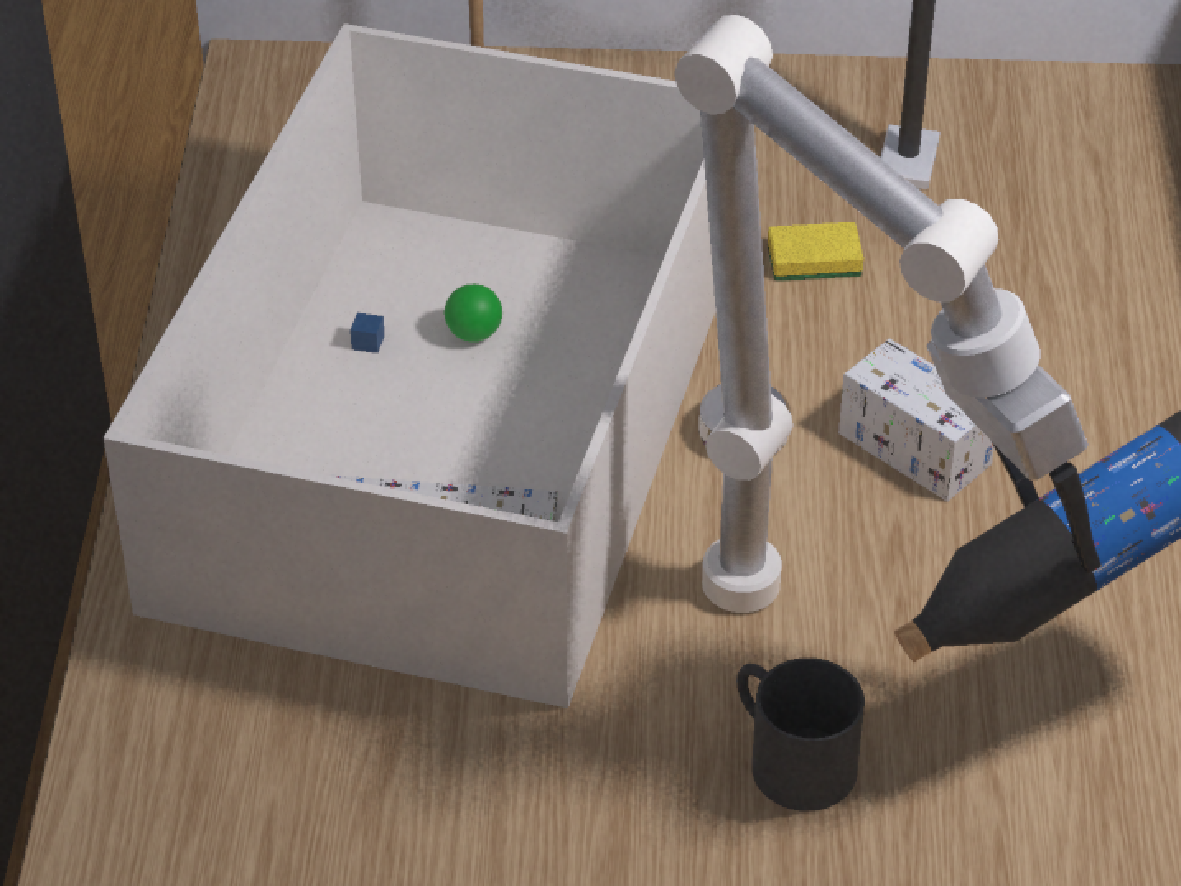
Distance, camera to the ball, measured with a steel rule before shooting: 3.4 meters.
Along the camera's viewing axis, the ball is 3.4 meters out.
